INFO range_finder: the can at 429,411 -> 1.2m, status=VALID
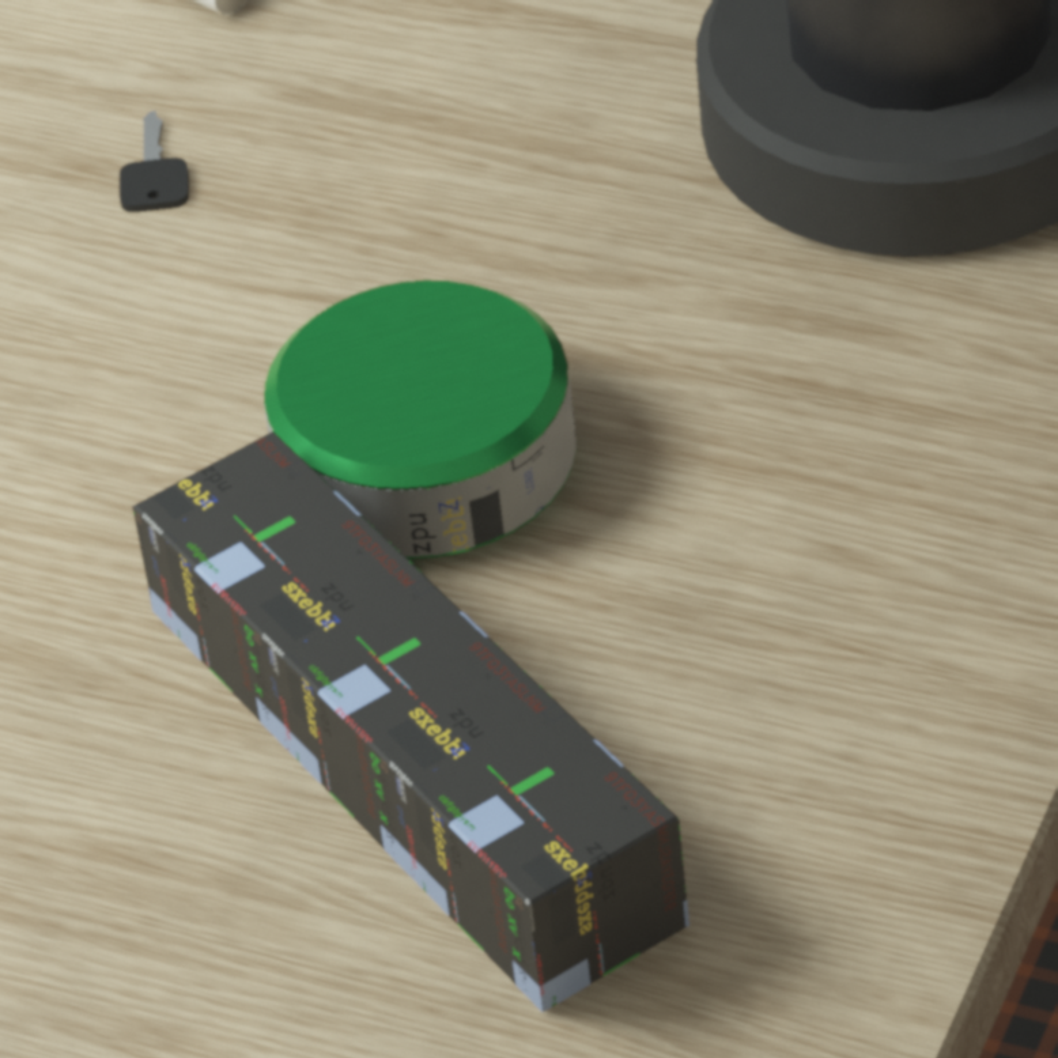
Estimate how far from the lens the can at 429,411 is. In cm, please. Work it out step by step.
Depth ≈ 120.0 cm (given)
There's nothing to calculate: the depth is 120.0 cm.
